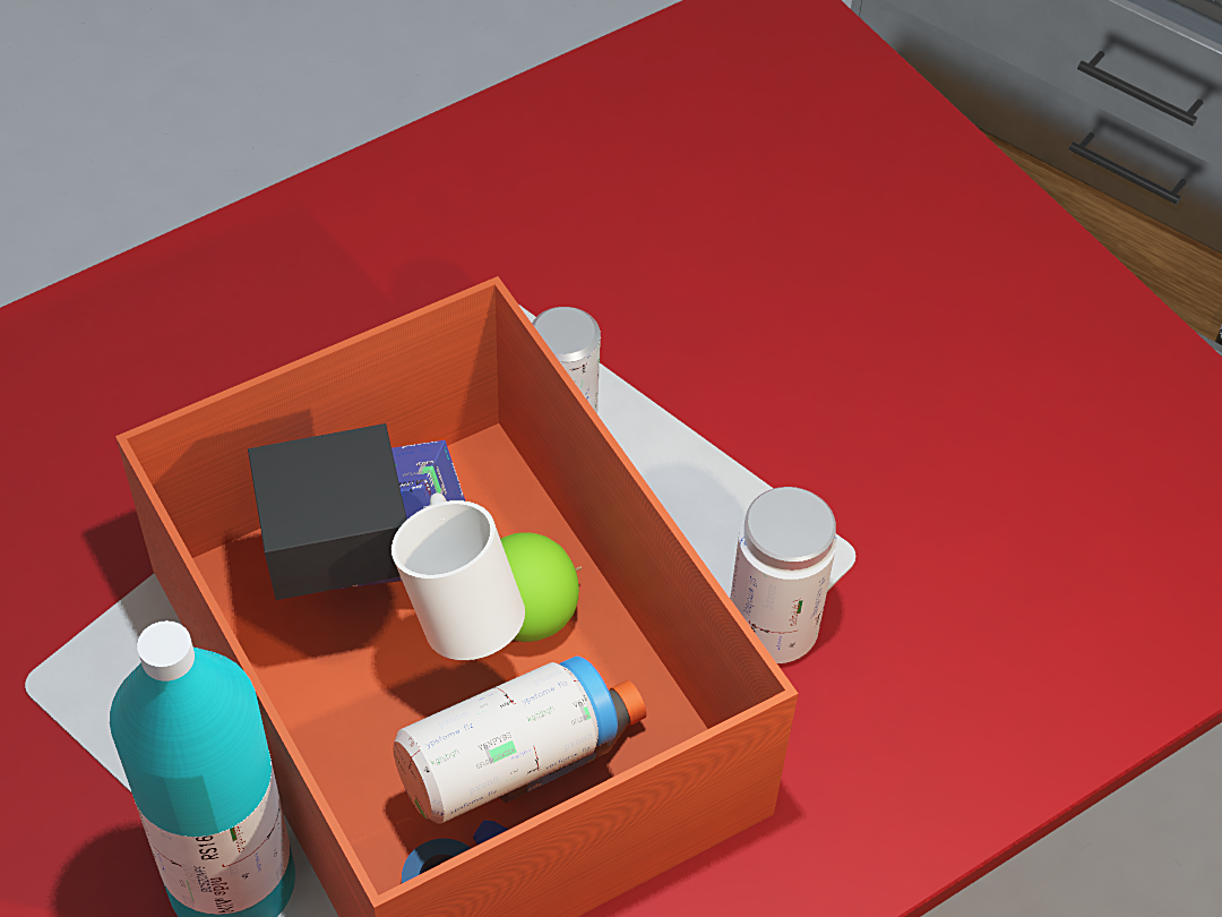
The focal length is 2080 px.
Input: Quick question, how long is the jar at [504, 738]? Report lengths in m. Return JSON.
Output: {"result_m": 0.15}
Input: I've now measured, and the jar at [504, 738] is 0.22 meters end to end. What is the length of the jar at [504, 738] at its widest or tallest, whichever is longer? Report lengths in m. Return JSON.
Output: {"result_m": 0.22}
